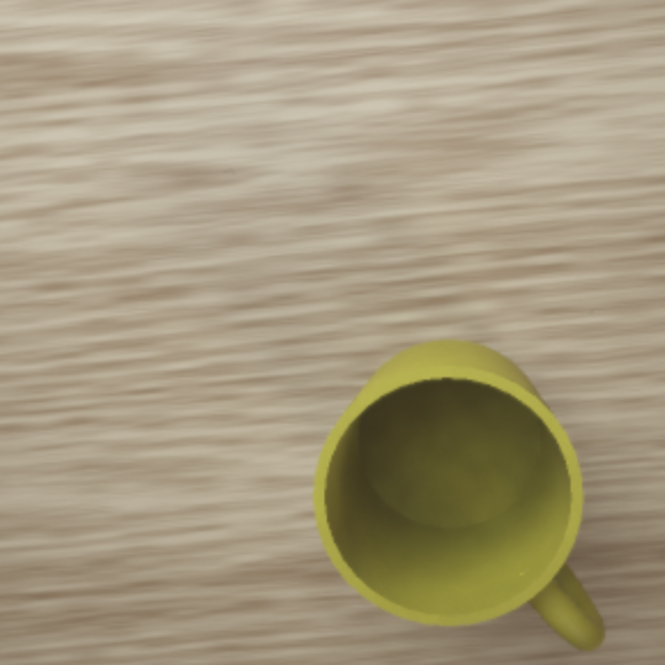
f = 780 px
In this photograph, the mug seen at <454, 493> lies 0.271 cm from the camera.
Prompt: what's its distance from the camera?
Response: I think there's been a mix-up: it looks like 0.271 metres, not 0.271 cm.

